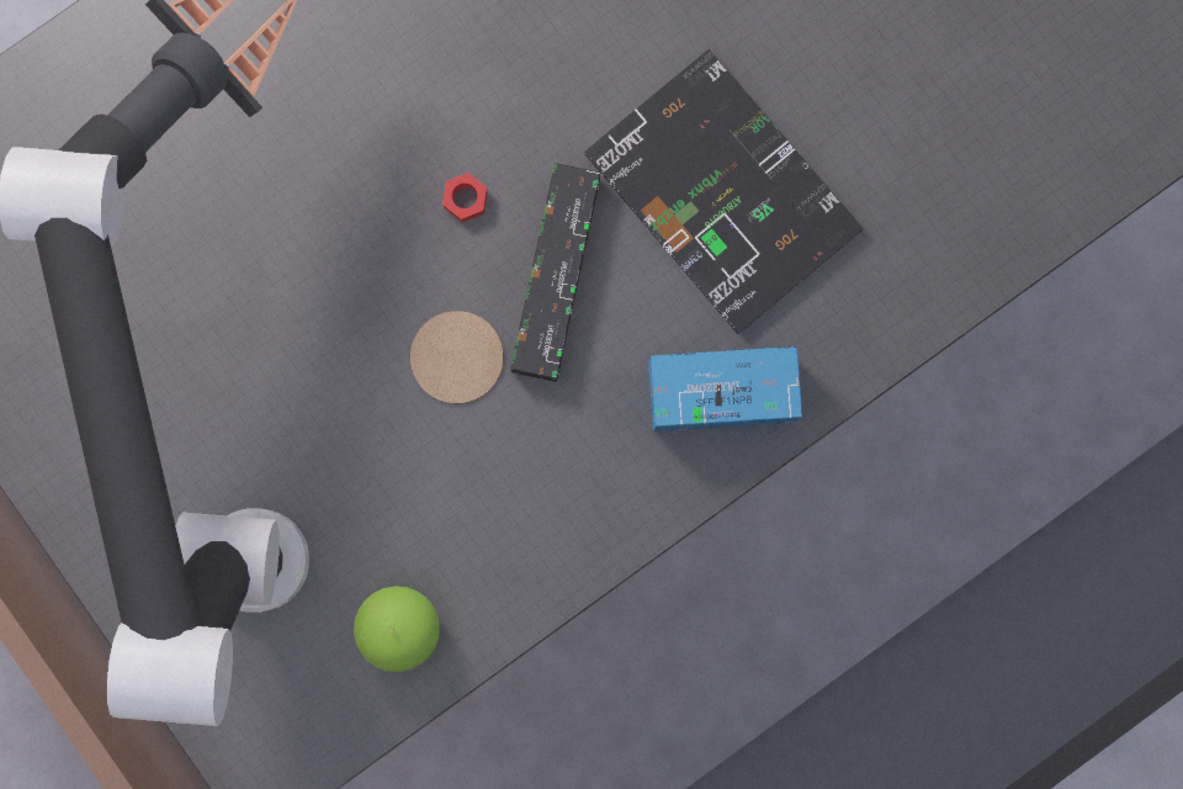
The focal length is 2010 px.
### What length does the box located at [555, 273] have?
It's about 0.2 m long.

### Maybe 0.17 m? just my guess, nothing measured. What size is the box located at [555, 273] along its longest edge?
Roughly 0.2 m at its longest.

